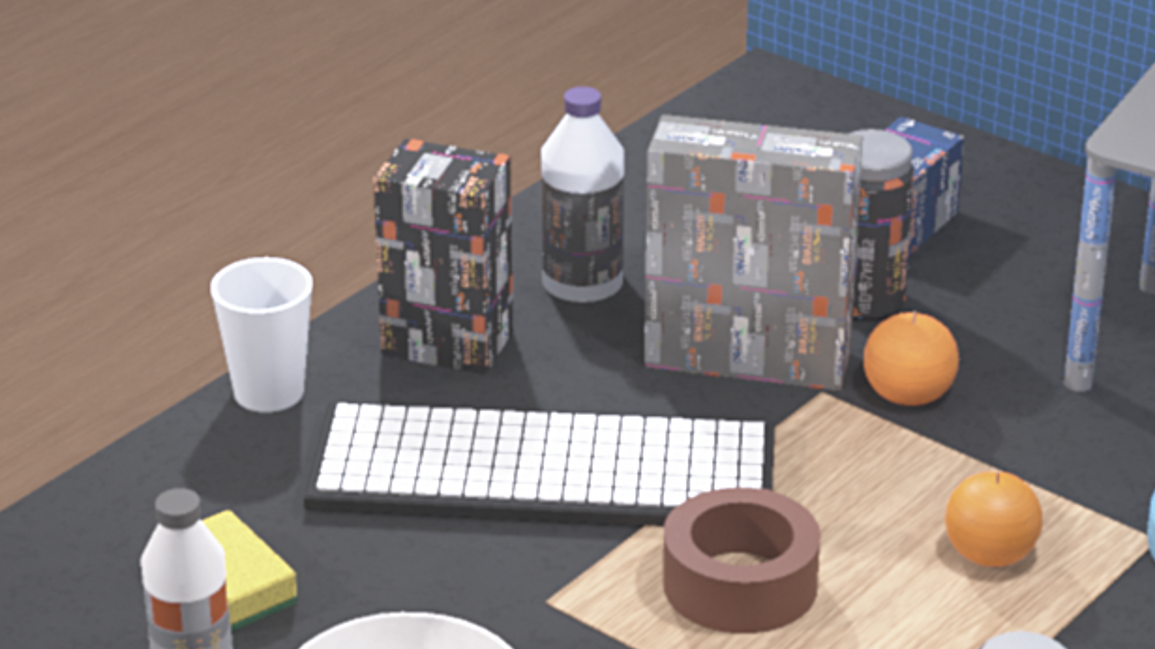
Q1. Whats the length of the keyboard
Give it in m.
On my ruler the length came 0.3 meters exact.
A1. 0.3 meters

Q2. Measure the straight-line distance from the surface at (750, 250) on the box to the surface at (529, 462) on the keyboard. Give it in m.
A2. 0.21 meters

